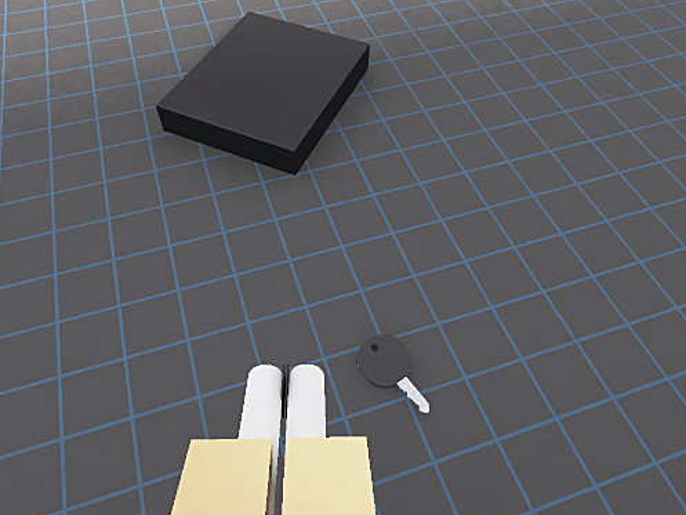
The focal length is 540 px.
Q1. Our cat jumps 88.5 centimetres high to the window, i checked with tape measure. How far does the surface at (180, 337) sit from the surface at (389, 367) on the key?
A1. 11 centimetres

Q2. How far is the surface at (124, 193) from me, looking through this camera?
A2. 33.8 centimetres

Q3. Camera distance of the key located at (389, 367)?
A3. 27.2 centimetres

